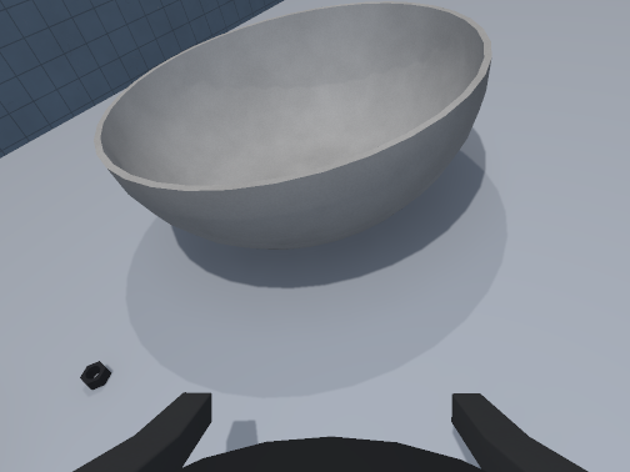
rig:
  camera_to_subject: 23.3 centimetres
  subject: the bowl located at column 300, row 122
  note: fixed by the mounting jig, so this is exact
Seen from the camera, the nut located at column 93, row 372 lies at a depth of 15.1 centimetres.
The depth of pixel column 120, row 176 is 13.5 centimetres.
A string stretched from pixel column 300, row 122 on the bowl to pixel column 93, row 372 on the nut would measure 14.8 centimetres.
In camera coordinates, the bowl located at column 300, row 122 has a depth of 23.3 centimetres.
